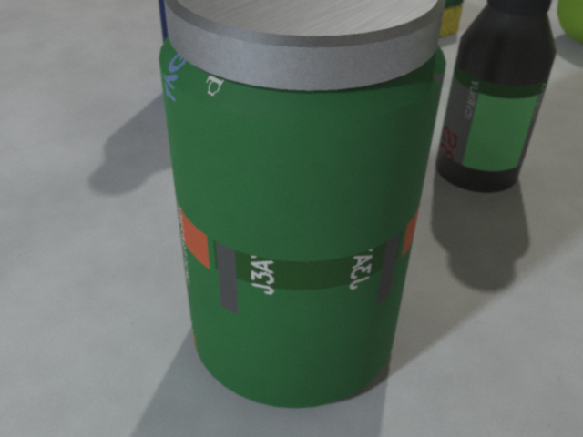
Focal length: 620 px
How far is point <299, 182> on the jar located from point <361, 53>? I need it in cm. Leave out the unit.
3.7
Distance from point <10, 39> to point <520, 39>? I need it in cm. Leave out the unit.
39.3
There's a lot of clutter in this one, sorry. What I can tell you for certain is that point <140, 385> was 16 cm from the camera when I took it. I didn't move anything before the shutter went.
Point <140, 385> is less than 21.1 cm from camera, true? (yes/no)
yes
